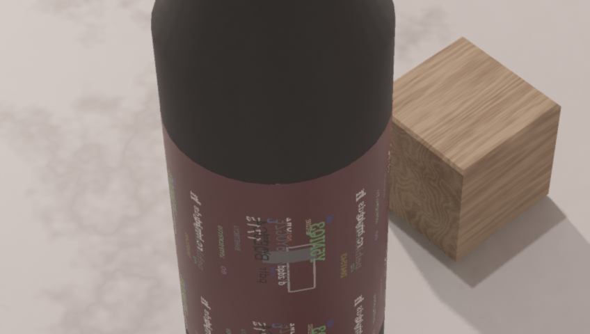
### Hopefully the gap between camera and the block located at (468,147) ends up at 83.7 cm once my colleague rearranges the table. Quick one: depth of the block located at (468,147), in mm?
641 mm

